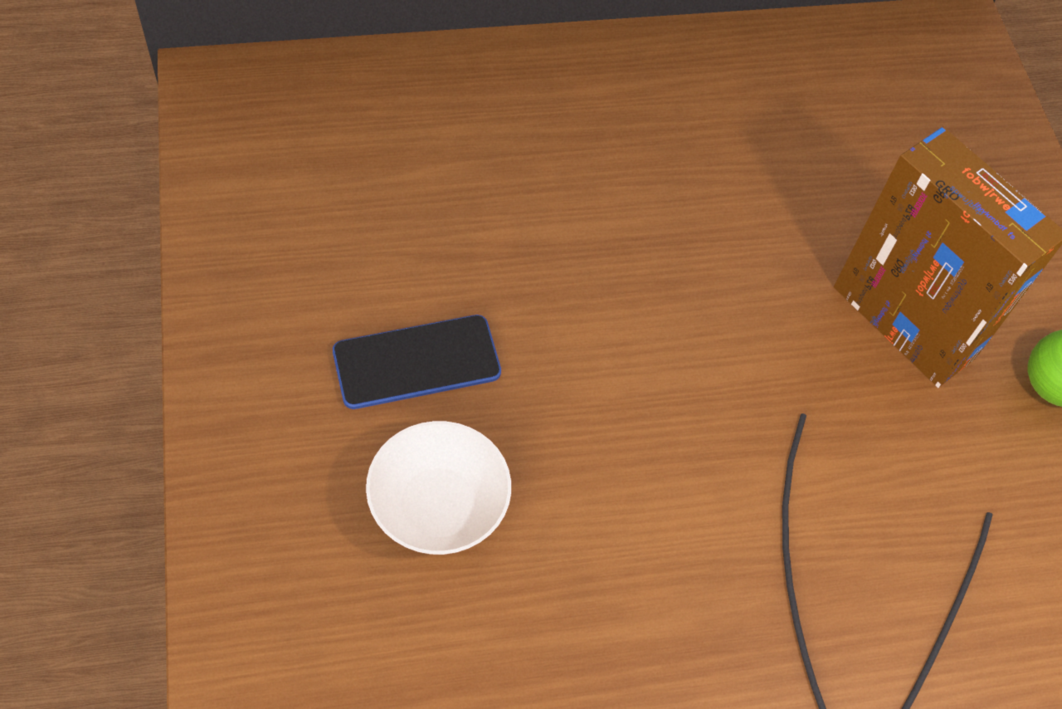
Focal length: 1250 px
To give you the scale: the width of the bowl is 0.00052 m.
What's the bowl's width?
Roughly 0.131 m. The 0.00052 m figure must have the wrong number or unit.

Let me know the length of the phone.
0.157 m

